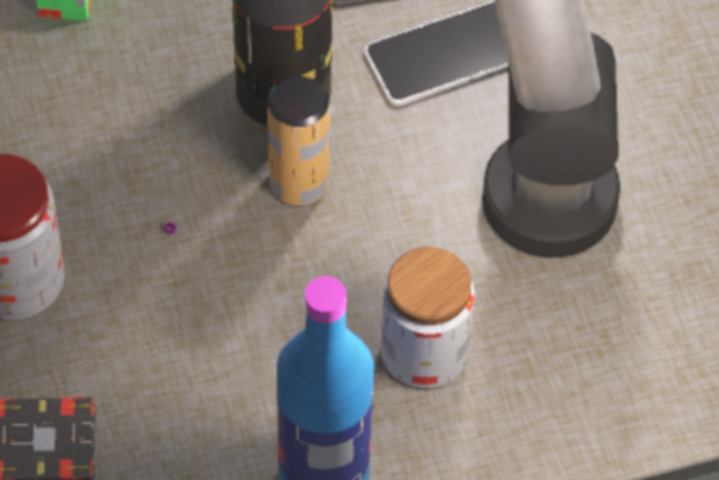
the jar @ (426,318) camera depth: 2.22 metres
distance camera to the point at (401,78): 2.47 metres
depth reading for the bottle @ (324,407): 2.09 metres
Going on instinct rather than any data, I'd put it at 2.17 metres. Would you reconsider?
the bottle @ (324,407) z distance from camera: 2.09 metres
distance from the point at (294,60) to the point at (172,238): 0.19 metres
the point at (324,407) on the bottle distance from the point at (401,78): 0.48 metres
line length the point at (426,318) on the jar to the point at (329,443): 0.15 metres
